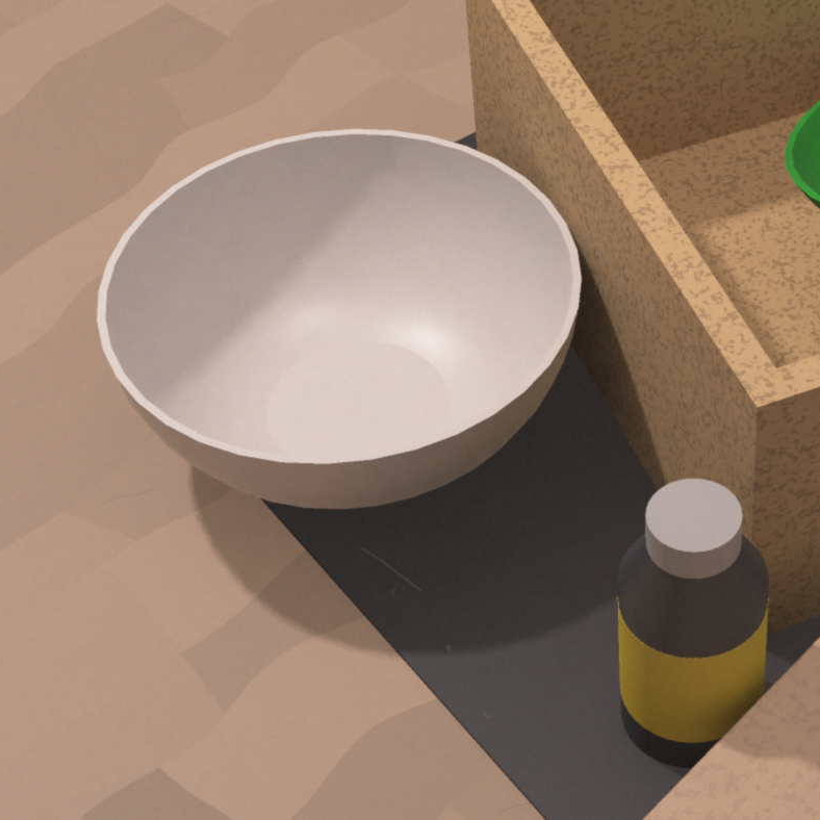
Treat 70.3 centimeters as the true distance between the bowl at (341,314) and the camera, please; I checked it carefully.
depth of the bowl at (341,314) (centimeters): 70.3
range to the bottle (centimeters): 55.8
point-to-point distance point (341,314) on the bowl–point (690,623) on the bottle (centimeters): 19.5
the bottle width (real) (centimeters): 3.6
